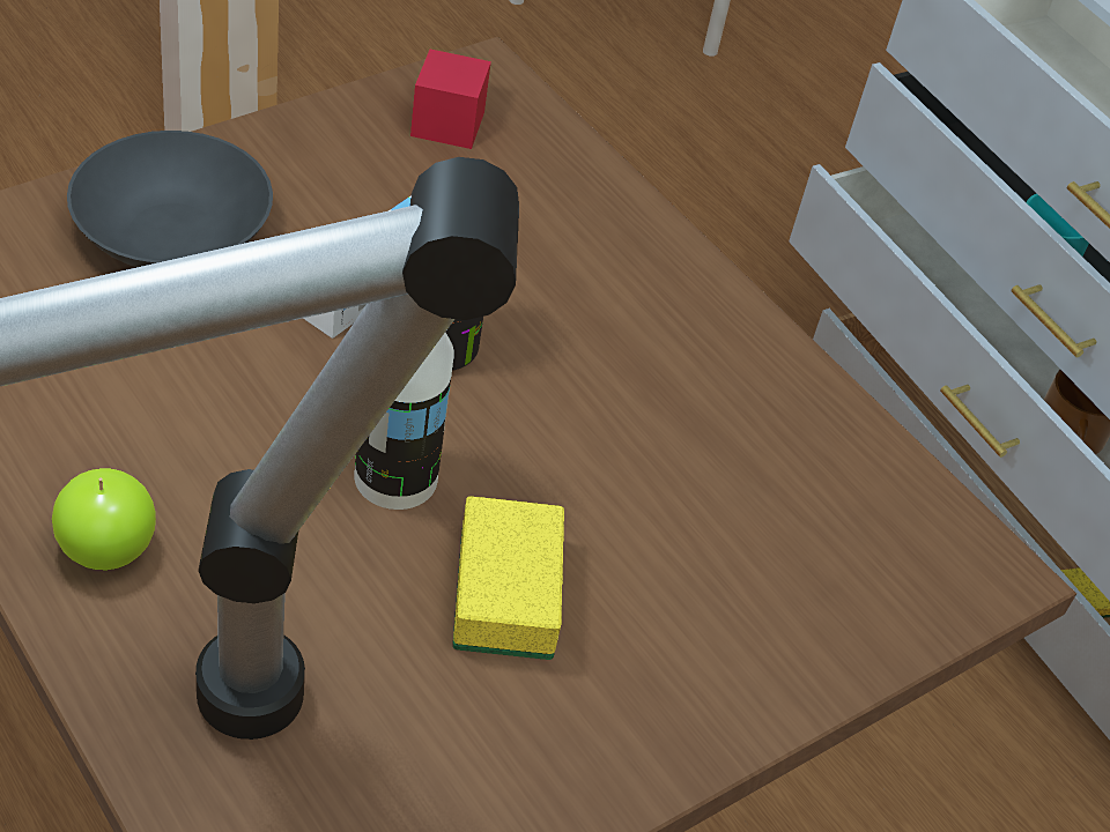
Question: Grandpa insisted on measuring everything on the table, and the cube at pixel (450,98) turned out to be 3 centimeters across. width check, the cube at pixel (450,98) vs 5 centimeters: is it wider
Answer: No

